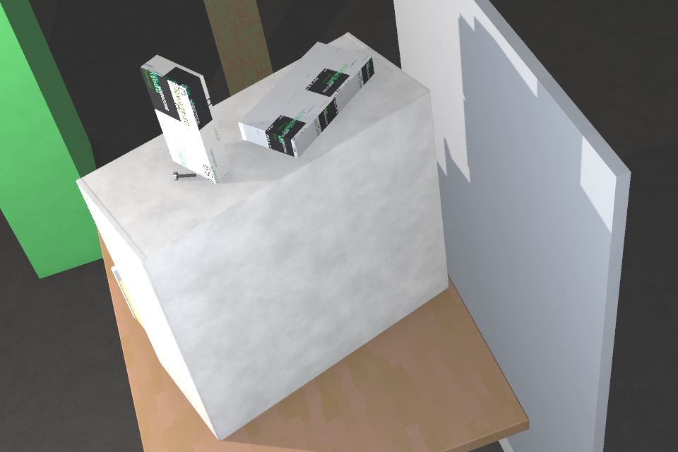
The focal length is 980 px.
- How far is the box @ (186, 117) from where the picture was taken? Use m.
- I'd say 1.3 m.
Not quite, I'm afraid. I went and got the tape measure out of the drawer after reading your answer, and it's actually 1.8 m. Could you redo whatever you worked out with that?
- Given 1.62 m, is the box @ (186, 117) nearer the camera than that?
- No.
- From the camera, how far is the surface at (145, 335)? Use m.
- That's 2.48 m.
